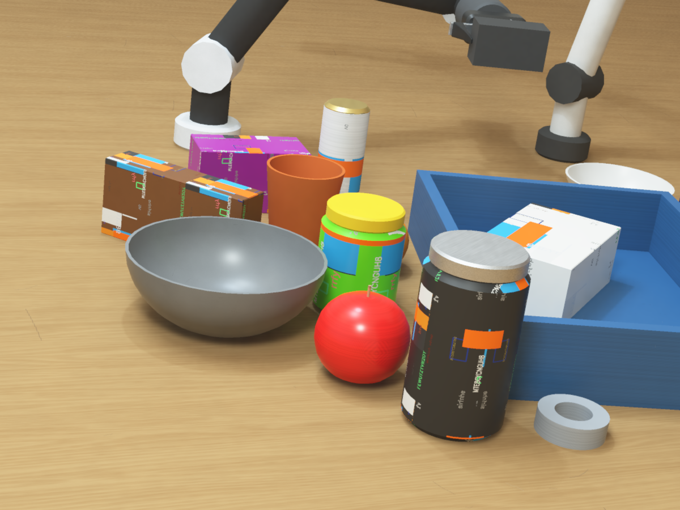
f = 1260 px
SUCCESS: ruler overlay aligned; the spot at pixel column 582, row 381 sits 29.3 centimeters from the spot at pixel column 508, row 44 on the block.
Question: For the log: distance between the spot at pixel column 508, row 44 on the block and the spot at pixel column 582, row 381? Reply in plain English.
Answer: I get 29.3 centimeters.

